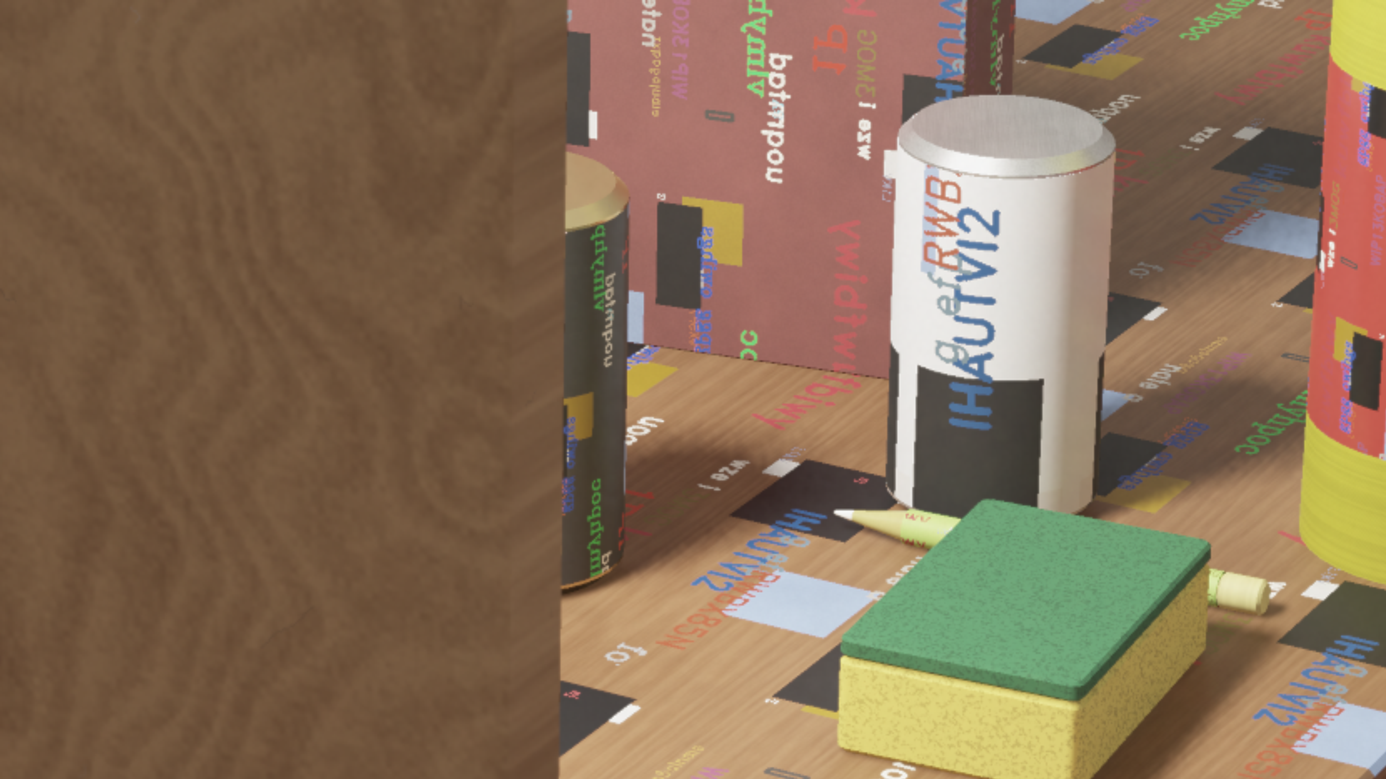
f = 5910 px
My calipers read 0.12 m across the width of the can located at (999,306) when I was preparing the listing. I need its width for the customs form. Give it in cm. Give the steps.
True size = 12.0 cm (from the question)
So the width is 12.0 cm.
